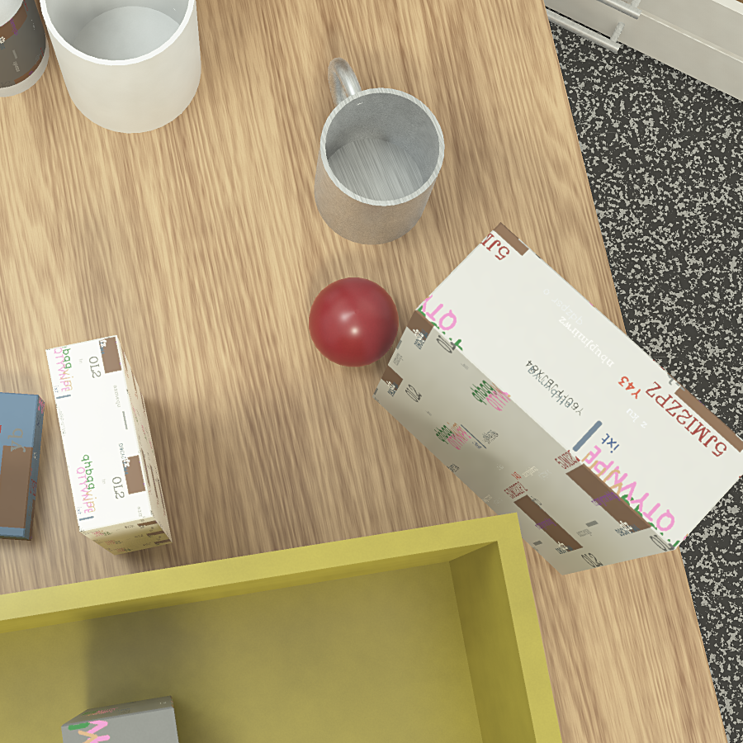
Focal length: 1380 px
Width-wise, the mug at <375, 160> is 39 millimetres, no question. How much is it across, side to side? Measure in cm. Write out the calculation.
Physical size = 3.9 cm, as given
Answer: 3.9 cm
